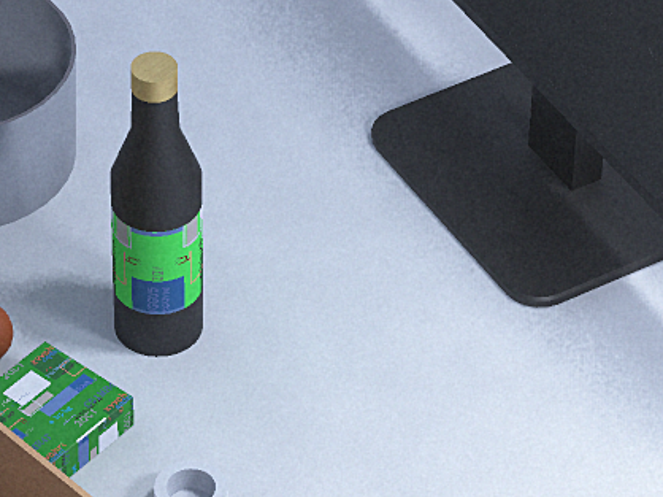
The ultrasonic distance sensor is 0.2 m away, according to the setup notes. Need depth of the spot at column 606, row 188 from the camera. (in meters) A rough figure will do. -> 2.7
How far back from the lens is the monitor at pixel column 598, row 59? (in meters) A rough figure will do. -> 2.6
